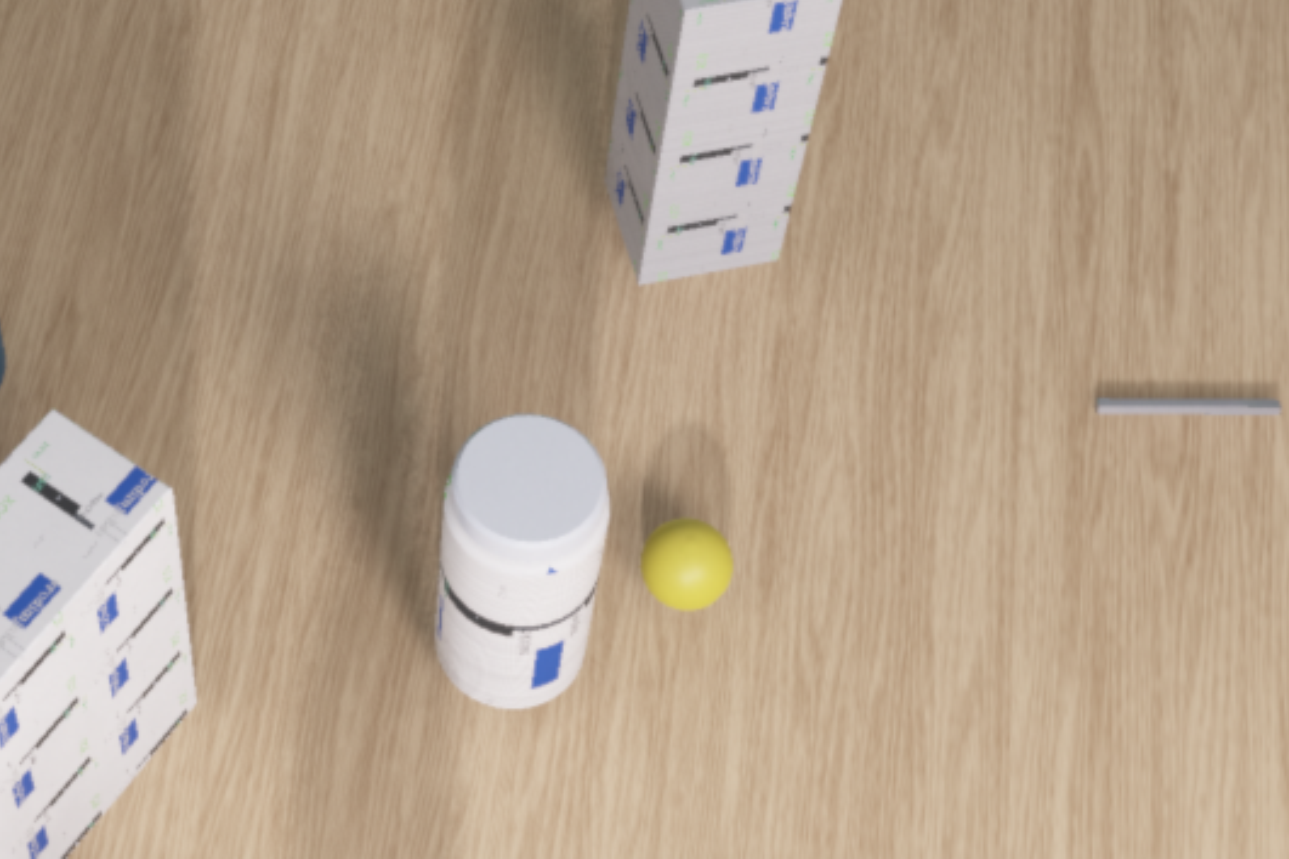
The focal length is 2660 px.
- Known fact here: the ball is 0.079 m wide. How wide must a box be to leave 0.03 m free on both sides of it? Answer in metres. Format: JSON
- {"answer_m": 0.139}
